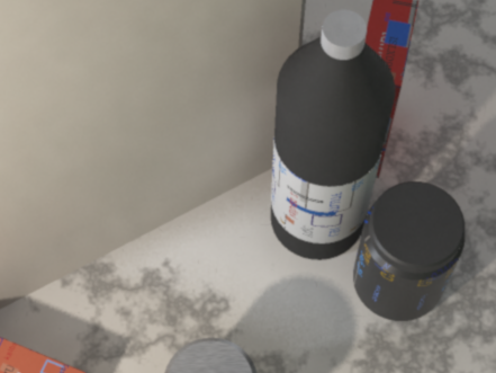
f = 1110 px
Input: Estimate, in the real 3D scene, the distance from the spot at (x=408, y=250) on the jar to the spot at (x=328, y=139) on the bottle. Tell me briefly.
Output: Around 13.3 cm.
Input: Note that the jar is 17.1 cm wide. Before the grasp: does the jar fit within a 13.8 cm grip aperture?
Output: No
